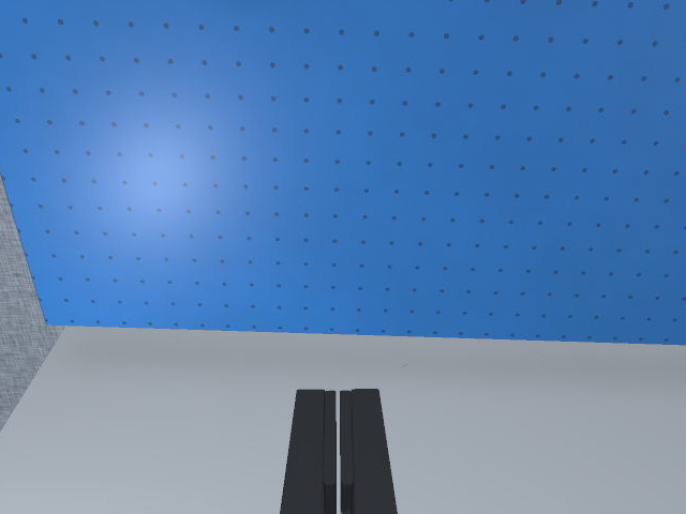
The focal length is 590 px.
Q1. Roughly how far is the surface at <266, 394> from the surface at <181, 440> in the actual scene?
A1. 5.9 centimeters.

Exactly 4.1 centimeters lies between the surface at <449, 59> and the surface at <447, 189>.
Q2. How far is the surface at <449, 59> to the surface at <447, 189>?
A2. 4.1 centimeters.

